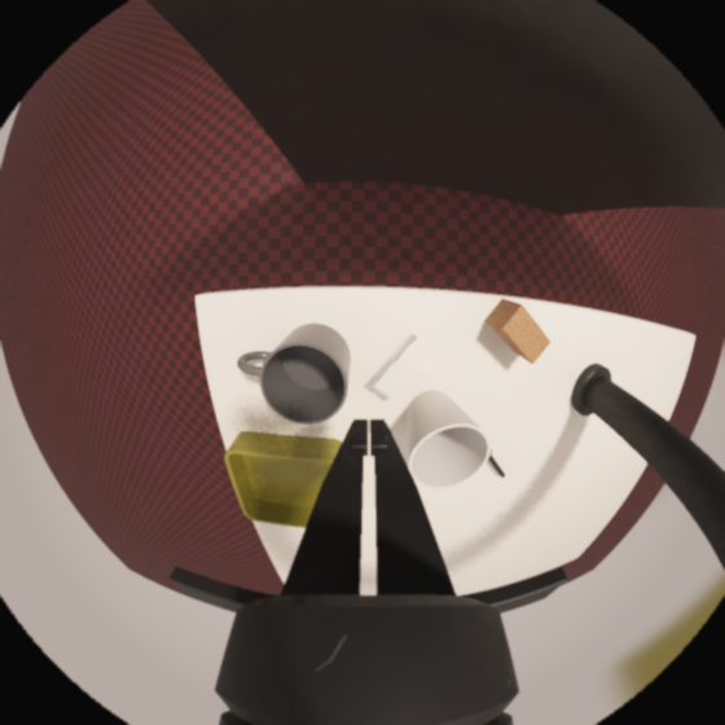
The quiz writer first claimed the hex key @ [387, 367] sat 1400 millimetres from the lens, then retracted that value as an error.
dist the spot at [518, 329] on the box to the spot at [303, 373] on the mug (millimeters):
251
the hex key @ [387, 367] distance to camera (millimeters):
309
